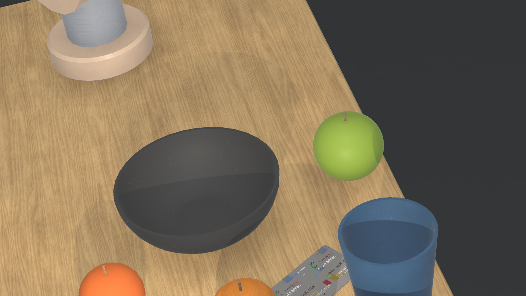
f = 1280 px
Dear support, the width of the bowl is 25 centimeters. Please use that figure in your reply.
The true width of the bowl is 25 centimeters.
